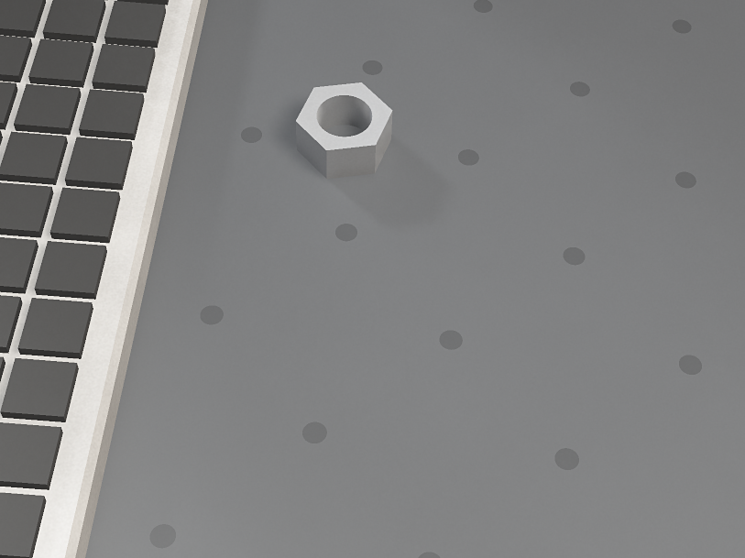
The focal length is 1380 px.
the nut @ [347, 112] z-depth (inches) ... 16.9
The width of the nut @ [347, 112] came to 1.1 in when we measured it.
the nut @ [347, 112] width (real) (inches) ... 1.1
